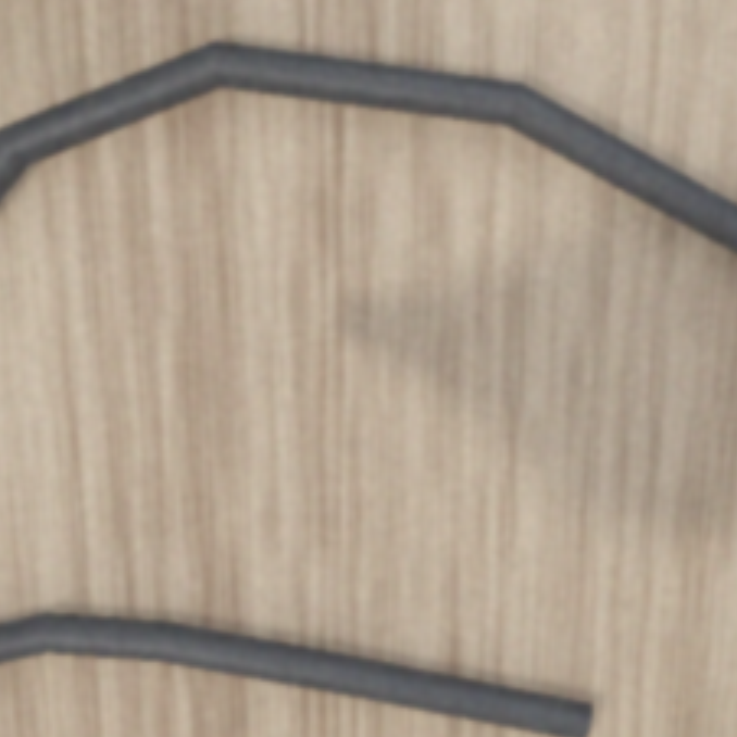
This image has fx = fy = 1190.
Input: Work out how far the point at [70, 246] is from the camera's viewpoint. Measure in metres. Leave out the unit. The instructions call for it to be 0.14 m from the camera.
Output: 0.166
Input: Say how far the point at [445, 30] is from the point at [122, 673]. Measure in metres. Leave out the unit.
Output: 0.103
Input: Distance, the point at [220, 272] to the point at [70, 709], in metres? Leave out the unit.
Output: 0.071
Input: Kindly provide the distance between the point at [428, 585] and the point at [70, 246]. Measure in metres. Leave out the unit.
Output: 0.068
